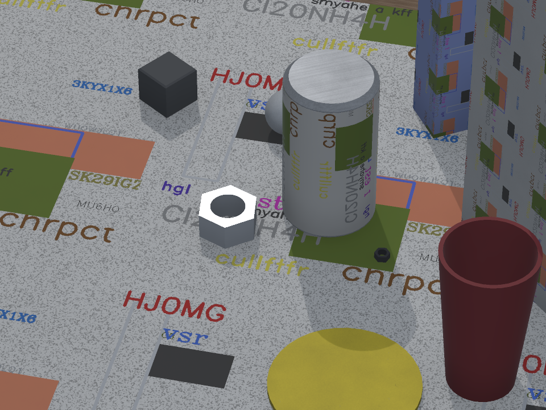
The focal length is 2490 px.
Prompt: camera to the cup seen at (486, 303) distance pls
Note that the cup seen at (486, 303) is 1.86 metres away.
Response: 1.86 metres

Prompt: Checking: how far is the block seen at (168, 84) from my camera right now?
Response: 2.18 metres

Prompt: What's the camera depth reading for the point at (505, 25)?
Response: 1.9 metres

